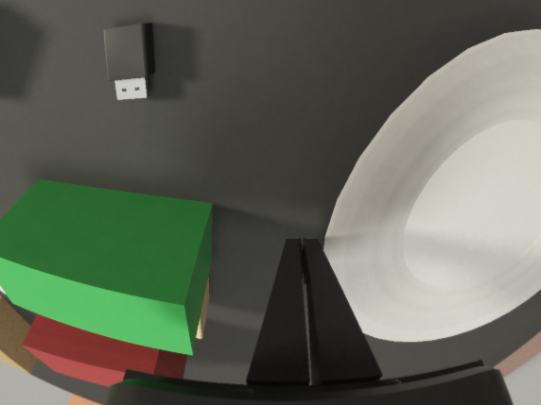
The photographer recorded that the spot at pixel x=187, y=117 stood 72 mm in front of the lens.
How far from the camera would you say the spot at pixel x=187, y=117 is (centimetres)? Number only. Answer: 7.2
